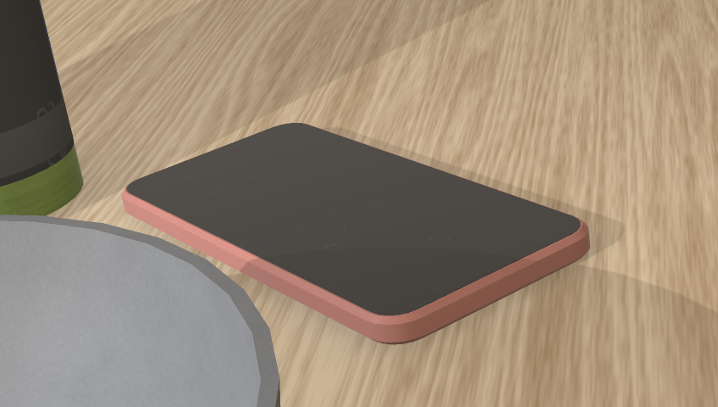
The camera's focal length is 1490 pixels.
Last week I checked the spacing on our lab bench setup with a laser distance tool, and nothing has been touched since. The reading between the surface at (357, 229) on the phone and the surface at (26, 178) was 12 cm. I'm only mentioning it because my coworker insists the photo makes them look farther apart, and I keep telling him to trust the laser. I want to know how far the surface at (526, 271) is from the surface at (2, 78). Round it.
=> 18 cm
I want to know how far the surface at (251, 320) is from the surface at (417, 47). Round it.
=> 34 cm
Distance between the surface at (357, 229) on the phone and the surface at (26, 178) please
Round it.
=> 12 cm
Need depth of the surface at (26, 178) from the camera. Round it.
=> 46 cm
